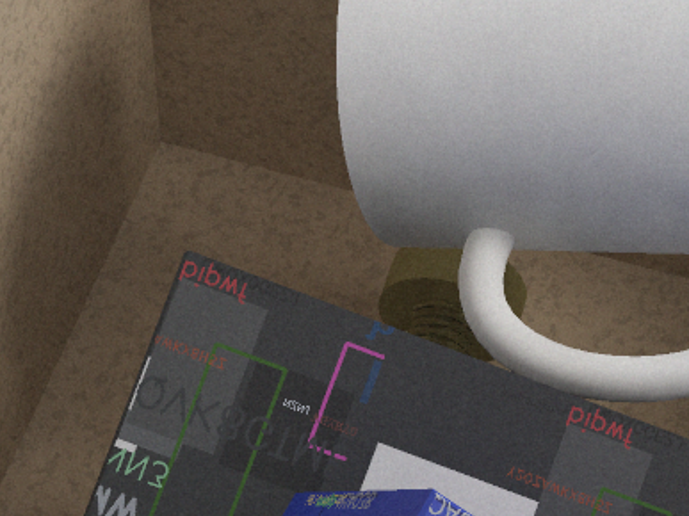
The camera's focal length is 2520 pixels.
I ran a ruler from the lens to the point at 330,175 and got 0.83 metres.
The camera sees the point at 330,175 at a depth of 0.83 metres.
